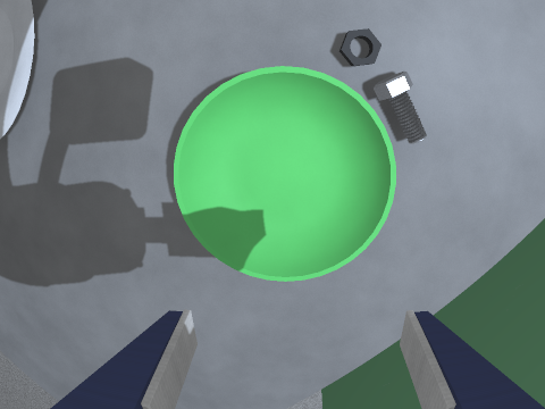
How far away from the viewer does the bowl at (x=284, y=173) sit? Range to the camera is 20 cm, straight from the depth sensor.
20 cm, as you mentioned.
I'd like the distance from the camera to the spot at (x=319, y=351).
Depth: 25.1 cm.
